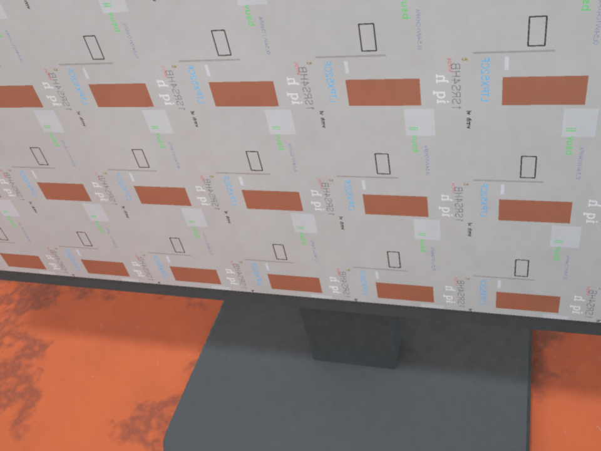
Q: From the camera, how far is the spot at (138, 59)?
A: 295 mm
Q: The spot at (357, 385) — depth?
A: 423 mm
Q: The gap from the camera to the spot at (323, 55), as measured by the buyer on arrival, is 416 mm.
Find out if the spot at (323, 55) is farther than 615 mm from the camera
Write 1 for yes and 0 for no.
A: 0
